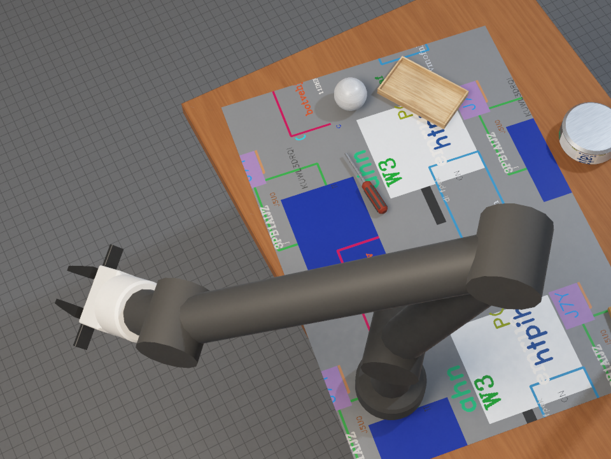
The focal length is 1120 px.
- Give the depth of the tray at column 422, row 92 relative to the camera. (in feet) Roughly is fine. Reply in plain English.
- It's 5 feet away.
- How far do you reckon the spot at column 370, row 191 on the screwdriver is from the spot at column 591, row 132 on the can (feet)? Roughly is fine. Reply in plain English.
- Somewhere around 1 foot.
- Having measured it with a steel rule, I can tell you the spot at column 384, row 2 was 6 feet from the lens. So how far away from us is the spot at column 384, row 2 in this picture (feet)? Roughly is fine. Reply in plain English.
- From what you told me, 6 feet.
